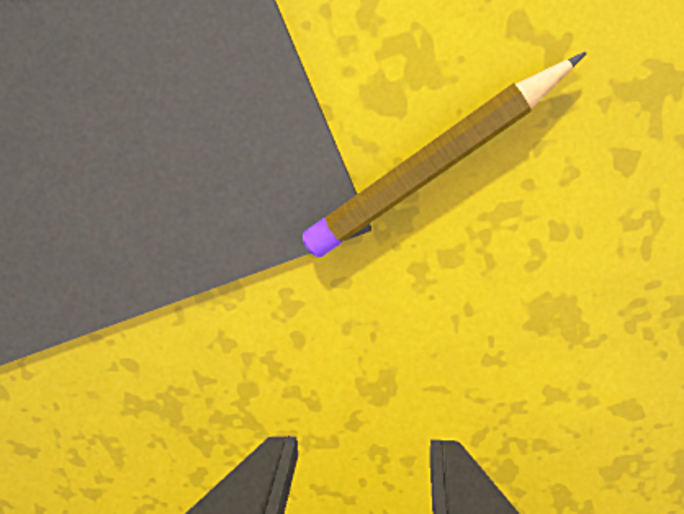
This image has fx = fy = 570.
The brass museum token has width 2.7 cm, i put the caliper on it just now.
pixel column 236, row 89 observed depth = 16 cm
